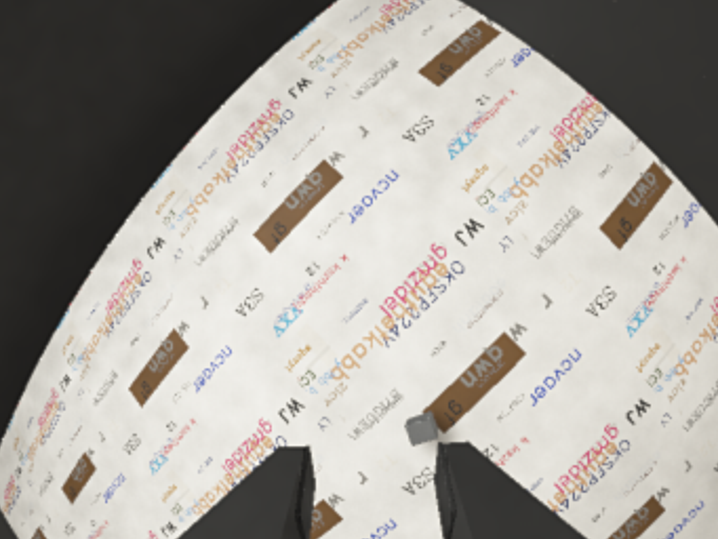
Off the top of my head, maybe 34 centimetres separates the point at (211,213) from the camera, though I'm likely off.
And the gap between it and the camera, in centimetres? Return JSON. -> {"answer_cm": 45}
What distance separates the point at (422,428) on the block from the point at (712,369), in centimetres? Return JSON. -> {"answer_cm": 32.2}
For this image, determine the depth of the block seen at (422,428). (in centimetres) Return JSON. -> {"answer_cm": 34.7}
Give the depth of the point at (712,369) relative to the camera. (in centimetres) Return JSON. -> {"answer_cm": 31.9}
